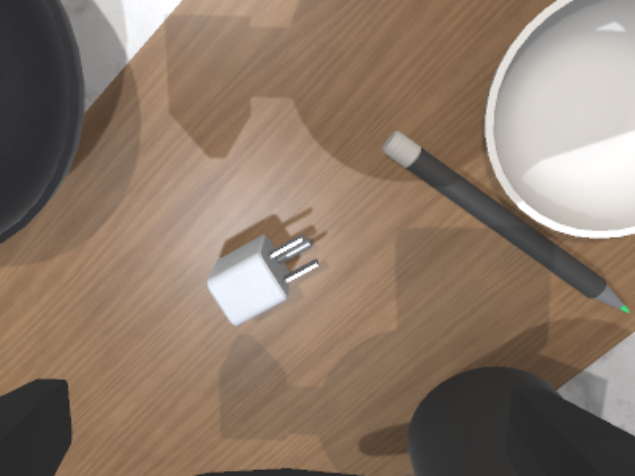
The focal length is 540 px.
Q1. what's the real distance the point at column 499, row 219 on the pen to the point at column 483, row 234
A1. Around 15mm

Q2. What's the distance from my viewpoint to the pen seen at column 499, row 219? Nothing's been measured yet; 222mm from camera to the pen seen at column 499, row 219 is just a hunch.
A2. Around 236mm

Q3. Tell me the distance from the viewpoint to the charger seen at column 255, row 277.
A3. Around 219mm

